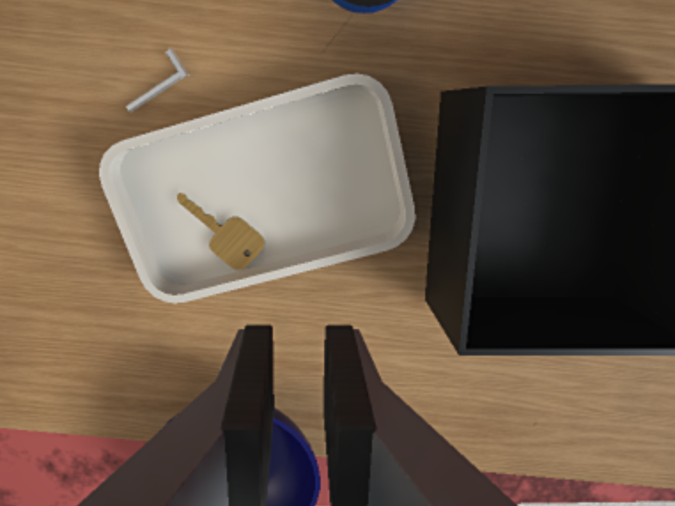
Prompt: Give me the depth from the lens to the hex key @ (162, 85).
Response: roughly 7.6 inches

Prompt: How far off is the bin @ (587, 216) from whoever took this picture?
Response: roughly 9.3 inches

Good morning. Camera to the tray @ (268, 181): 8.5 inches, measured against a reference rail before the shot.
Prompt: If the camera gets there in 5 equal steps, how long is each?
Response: 1.7 inches

